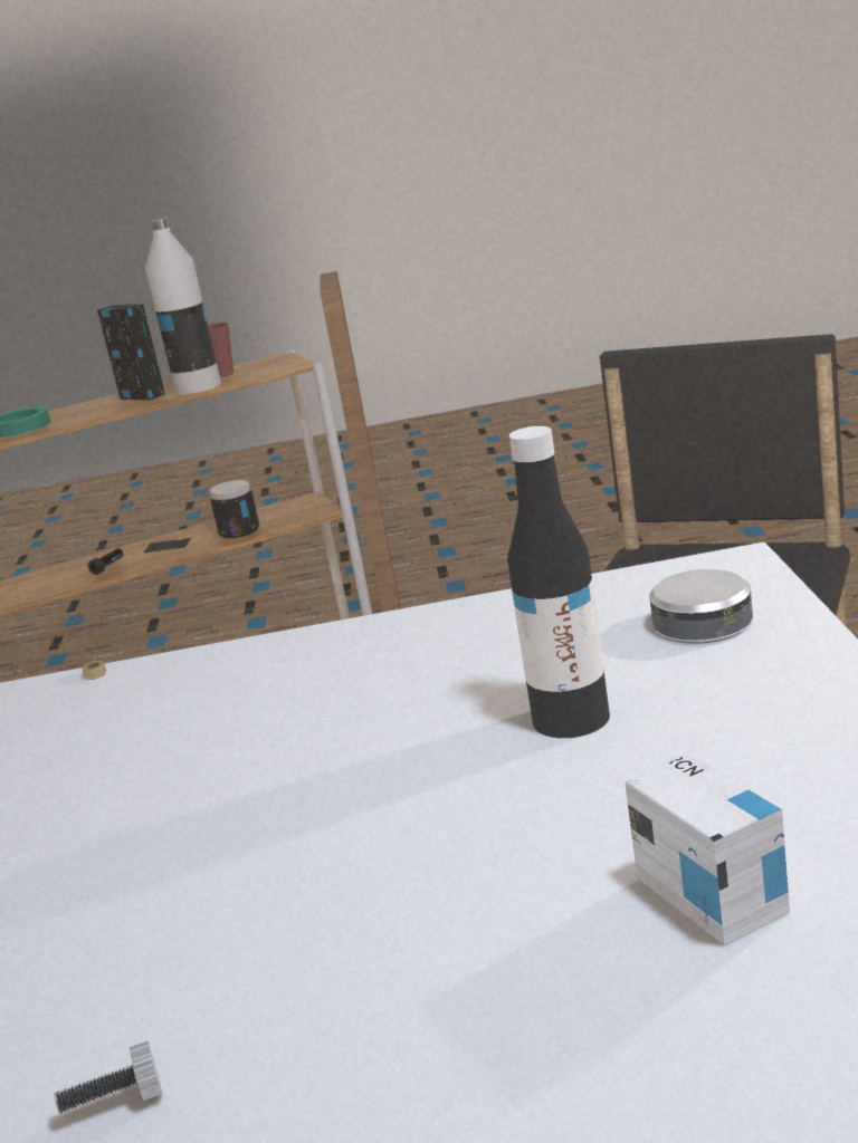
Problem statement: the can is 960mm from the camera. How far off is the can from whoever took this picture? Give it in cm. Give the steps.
Distance ~ 96.0 cm, as given
Answer: 96.0 cm
